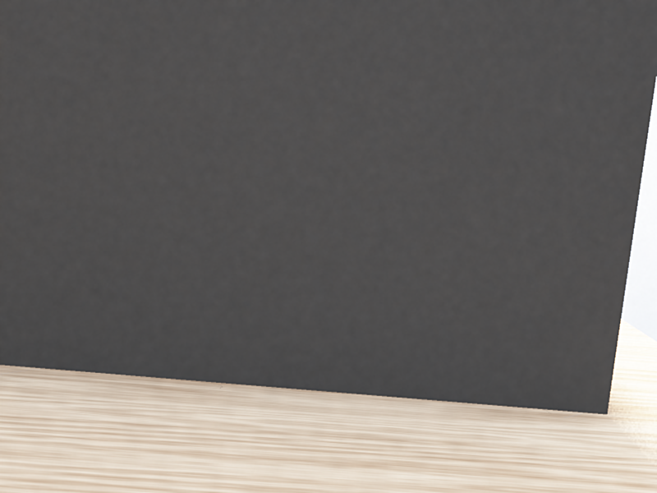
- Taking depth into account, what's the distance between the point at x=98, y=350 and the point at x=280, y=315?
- 6.5 centimeters
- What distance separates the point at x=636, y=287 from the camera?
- 259 centimeters
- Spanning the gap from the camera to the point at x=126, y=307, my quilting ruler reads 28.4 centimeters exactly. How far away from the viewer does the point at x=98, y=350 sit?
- 28.6 centimeters
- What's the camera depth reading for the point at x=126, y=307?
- 28.4 centimeters
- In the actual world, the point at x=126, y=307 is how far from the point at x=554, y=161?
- 15.7 centimeters
